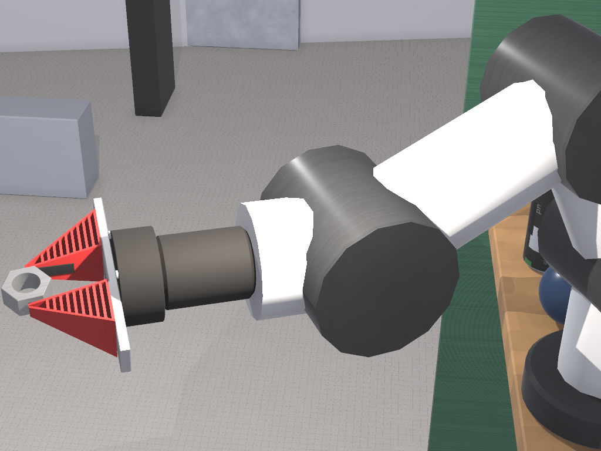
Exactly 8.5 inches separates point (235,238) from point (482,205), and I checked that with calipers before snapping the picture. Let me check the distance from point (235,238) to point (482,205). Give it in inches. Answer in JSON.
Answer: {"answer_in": 8.5}
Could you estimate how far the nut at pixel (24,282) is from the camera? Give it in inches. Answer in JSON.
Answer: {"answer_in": 32}
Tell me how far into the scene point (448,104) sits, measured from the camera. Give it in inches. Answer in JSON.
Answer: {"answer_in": 181.9}
